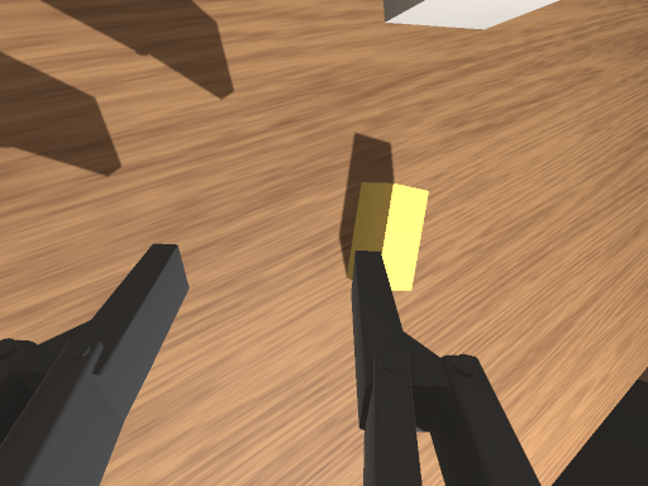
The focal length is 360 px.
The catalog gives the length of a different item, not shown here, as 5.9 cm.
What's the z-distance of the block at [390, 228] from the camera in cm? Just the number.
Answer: 17.7
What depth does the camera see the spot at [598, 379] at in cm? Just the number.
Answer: 41.4
